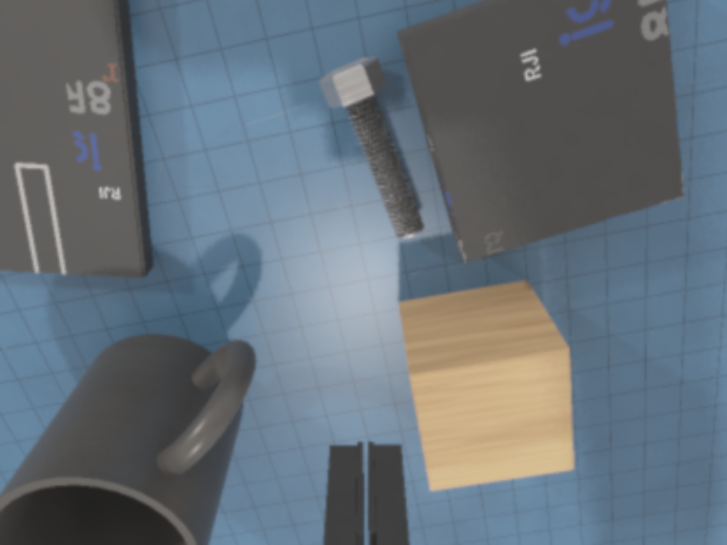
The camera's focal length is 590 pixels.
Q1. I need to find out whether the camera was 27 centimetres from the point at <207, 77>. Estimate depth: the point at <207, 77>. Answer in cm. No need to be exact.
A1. 21 centimetres

